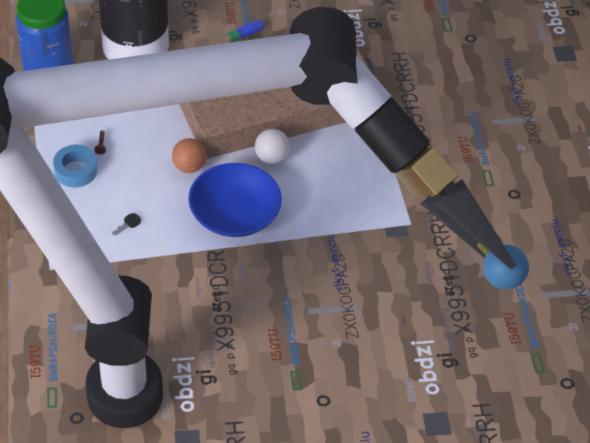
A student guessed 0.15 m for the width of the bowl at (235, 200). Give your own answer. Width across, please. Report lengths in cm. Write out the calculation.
Distance from the camera ≈ 177.1 cm
Edges: (188, 200), (281, 200)
Span in pixels = 281 − 188 = 93 px
Focal length ≈ 1490 px
True span = distance from the camera × span in pixels ÷ focal length = 177.1 × 93 ÷ 1490 = 11.1 cm
